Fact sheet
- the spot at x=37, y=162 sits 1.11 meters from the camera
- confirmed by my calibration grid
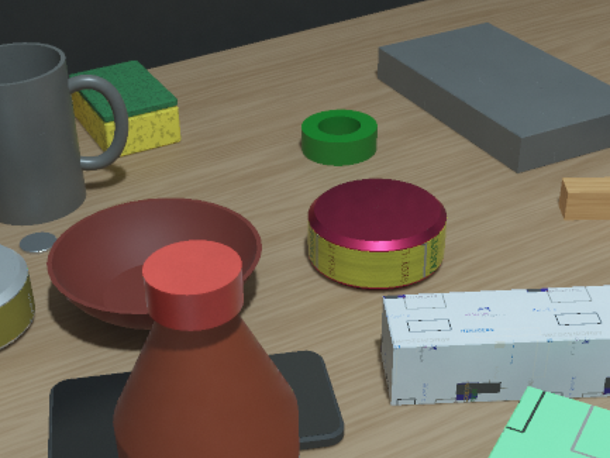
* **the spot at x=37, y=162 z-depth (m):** 1.11
